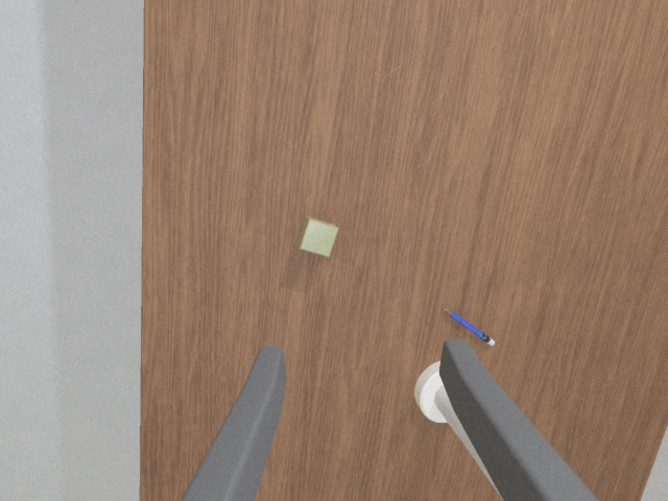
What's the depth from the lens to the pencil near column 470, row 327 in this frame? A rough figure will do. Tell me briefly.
Close to 17 in.
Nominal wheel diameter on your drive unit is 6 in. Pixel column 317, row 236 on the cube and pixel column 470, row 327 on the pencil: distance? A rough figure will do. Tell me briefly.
Close to 10 in.
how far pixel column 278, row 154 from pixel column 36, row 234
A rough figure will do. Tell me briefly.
approx 44 in
